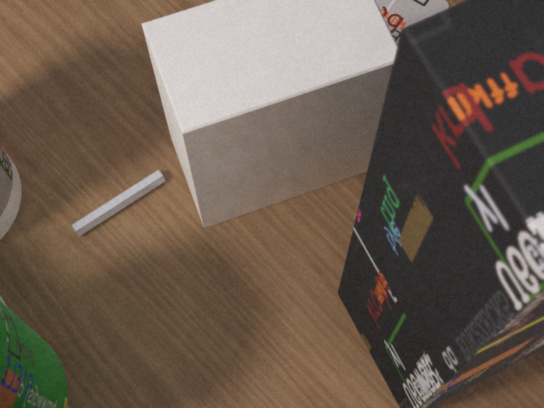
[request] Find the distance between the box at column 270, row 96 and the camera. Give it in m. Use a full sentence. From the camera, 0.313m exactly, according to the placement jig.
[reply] The camera depth at the box at column 270, row 96 is 0.313m.
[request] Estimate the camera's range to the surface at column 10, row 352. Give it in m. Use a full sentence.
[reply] Seen from the camera, the surface at column 10, row 352 lies at a depth of 0.288m.
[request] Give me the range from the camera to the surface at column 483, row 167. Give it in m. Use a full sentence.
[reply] The distance between the lens and the surface at column 483, row 167 is 0.182m.
